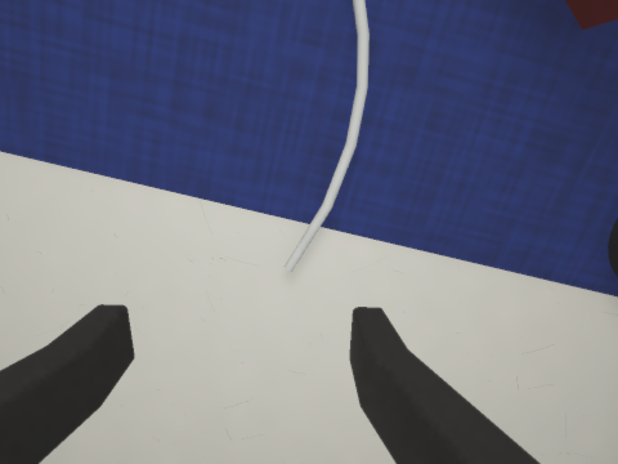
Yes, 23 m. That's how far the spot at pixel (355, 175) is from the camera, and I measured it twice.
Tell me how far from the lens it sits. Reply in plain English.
I think there's been a mix-up: it looks like 23.3 centimeters, not 23 m.

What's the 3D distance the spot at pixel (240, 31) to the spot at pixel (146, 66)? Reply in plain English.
Close to 6.1 centimeters.

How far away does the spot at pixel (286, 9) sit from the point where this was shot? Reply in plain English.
20.2 centimeters.

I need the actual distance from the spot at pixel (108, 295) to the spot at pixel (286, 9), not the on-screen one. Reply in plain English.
It's about 23 centimeters.

